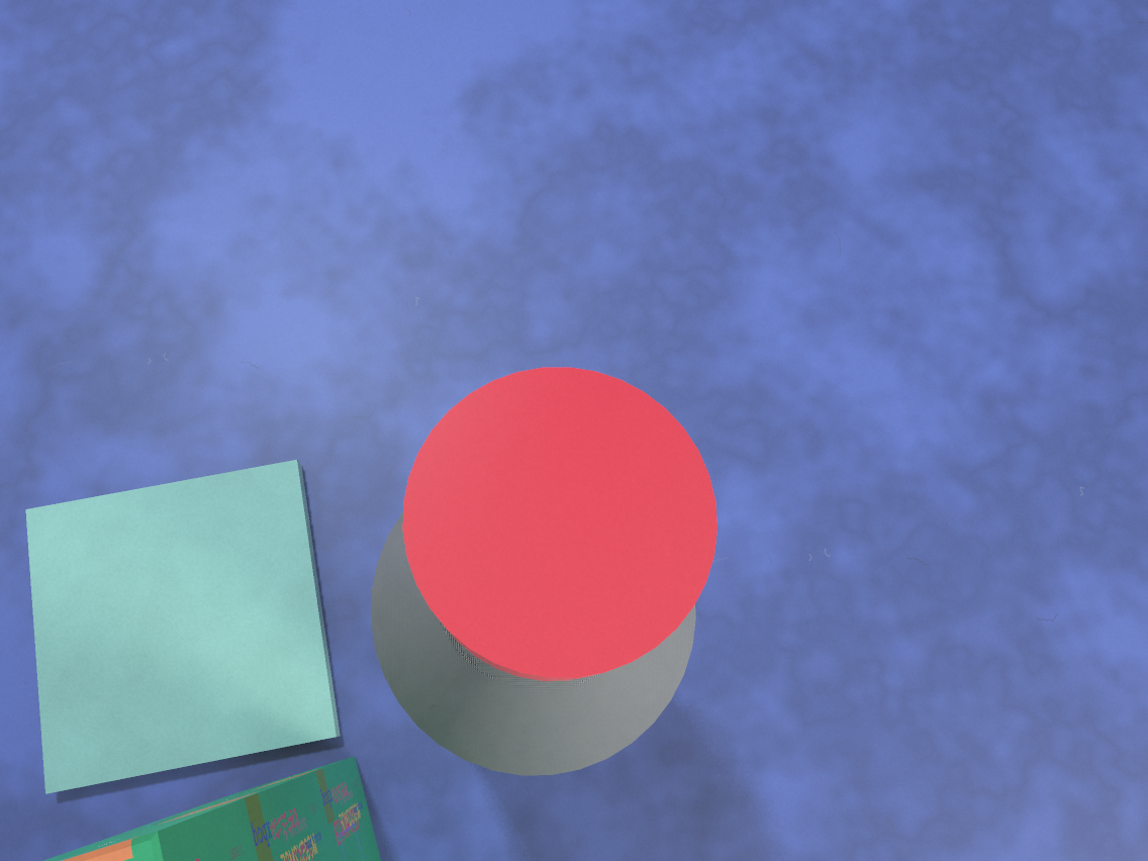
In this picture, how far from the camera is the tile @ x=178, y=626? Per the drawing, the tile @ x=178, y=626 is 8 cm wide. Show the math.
Actual size = 8.0 cm (given)
Edge pixels: (36, 651), (319, 599)
Size in the image = √((319 - 36)² + (651 - 599)²) = 288 px
Focal length ≈ 1010 px
Depth = focal length · actual size / size in the image = 1010 · 8.0 / 288 = 28.1 cm
